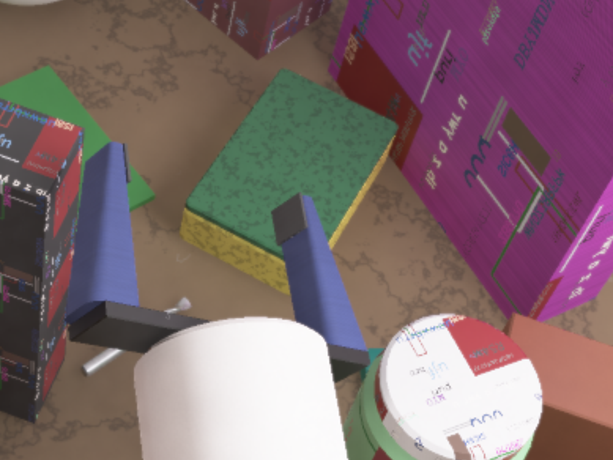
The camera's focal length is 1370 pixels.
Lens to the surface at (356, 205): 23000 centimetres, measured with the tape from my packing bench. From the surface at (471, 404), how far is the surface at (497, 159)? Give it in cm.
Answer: About 18.7 centimetres.
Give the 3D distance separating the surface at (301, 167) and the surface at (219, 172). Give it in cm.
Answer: About 4.4 centimetres.
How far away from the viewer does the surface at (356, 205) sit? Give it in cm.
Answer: About 73.9 centimetres, going by the photo. Is 23000 centimetres a typo?
